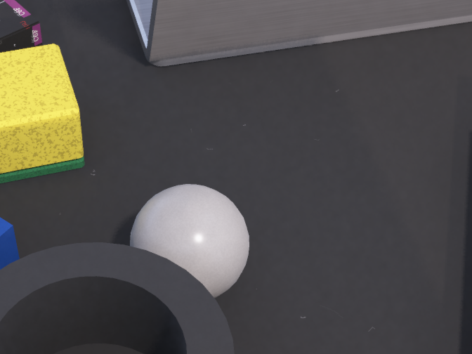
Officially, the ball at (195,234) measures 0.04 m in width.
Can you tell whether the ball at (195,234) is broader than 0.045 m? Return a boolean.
False
